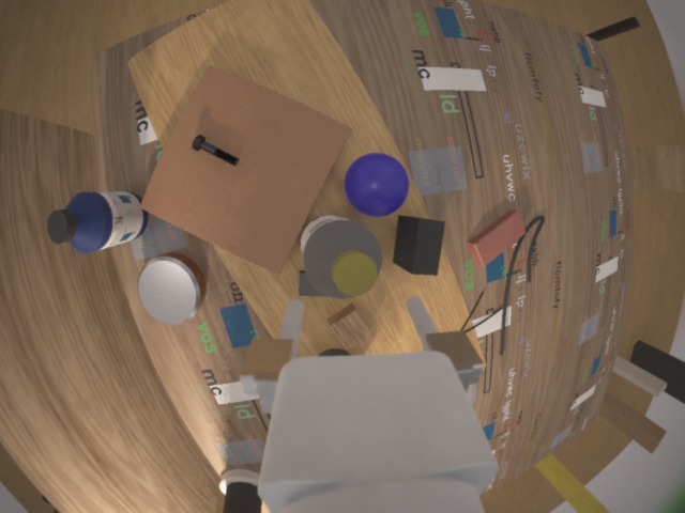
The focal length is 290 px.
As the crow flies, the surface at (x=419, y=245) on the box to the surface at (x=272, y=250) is 16 centimeters.
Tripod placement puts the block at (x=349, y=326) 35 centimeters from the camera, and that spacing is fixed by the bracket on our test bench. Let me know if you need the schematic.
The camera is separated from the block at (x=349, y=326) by 35 centimeters.
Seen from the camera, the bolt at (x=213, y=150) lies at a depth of 28 centimeters.
